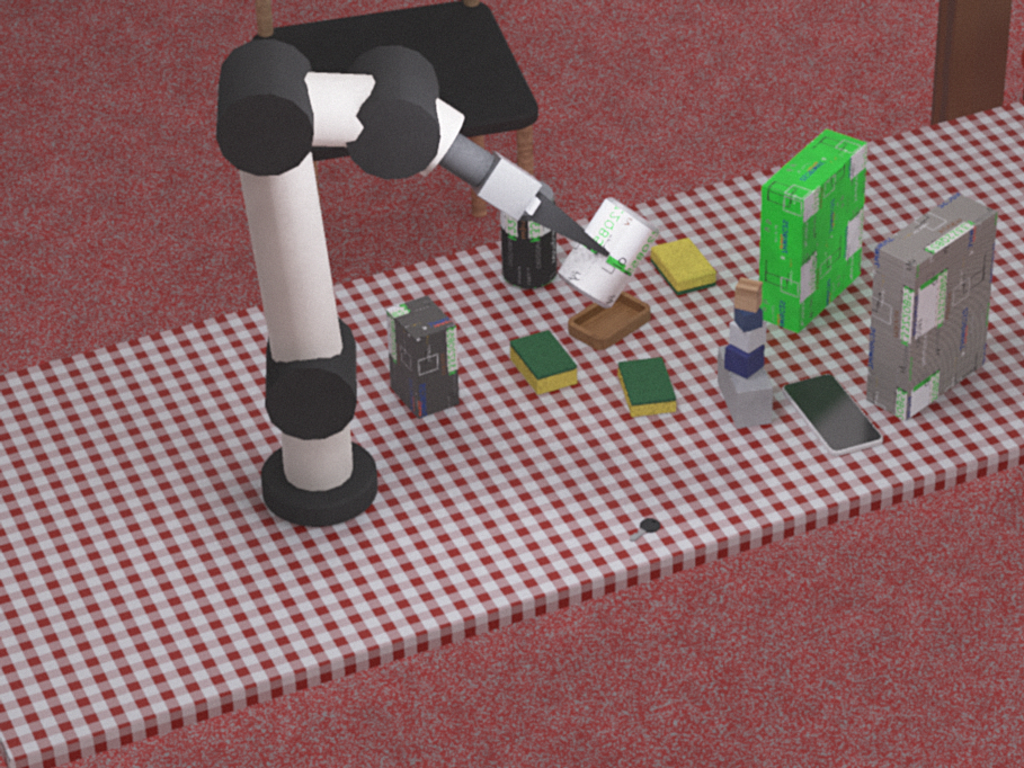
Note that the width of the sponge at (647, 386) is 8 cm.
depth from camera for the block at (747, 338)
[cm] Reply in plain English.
510 cm.

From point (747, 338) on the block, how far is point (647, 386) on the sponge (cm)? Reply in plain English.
Straight line: 21 cm.

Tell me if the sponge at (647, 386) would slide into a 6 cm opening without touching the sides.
no

